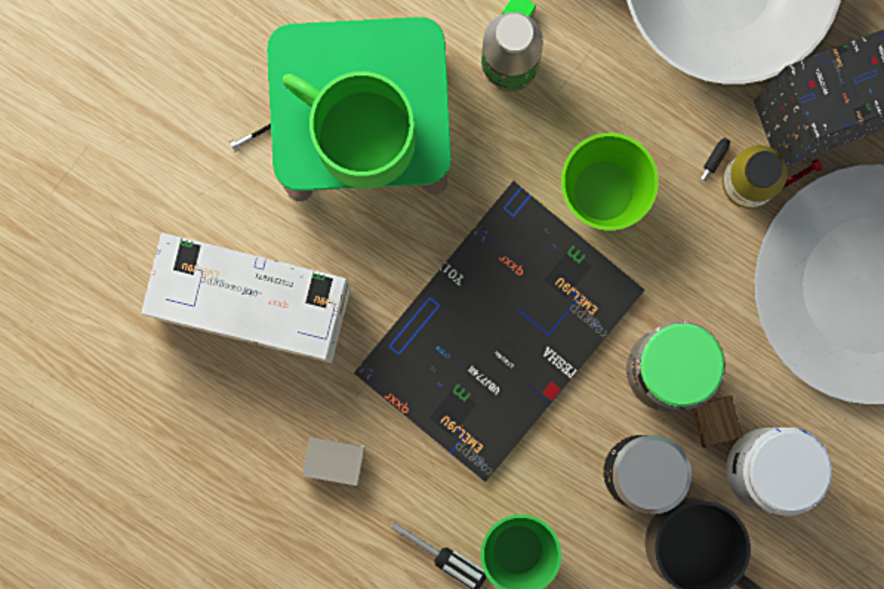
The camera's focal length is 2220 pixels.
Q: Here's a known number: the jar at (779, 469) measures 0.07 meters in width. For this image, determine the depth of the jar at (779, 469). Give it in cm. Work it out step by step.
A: True span = 7.0 cm (from the question)
Edge pixels: (778, 428), (778, 514)
Span in the image = 514 - 428 = 86 px
Distance from the camera = focal length × true span / span in the image = 2220 × 7.0 / 86 = 180.7 cm
